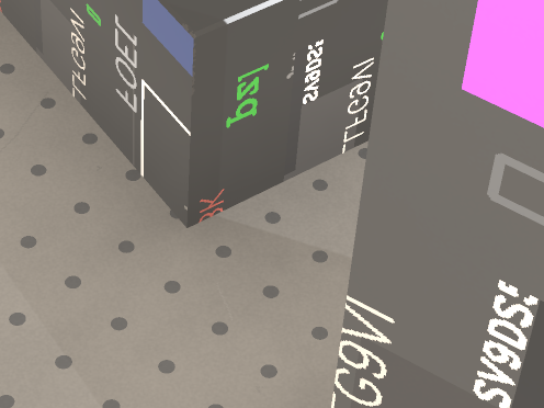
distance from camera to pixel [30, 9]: 44 centimetres
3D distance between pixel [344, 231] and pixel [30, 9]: 9 centimetres
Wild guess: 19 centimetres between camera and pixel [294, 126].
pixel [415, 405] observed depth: 29 centimetres
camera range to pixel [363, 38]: 41 centimetres
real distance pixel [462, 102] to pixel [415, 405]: 7 centimetres
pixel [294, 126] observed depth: 42 centimetres
